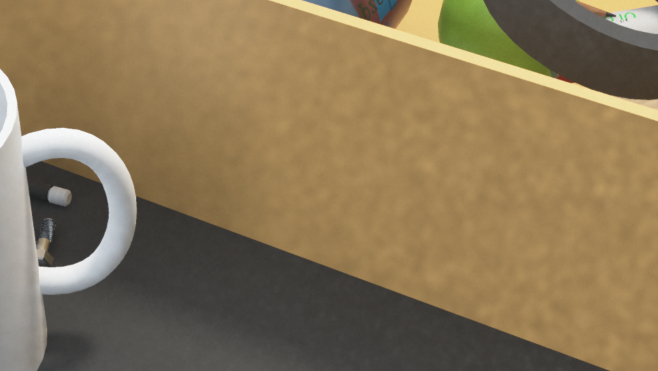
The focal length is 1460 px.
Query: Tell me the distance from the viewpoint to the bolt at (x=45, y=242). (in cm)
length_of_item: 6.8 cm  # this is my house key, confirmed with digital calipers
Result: 57.4 cm.
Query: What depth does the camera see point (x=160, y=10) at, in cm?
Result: 53.3 cm.
